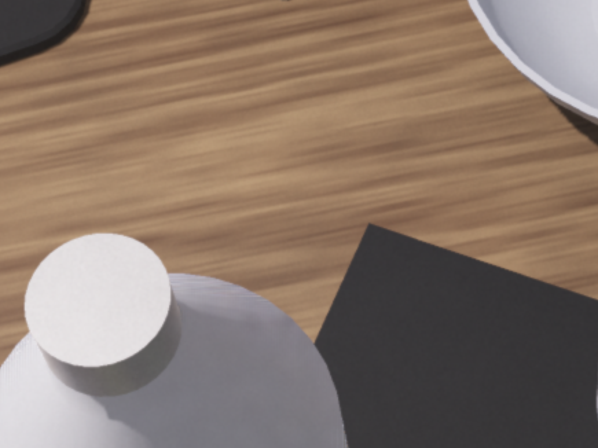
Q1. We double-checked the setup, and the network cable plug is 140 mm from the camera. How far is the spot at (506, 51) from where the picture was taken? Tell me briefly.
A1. That's 746 mm.

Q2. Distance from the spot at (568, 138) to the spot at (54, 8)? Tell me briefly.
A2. ~209 mm

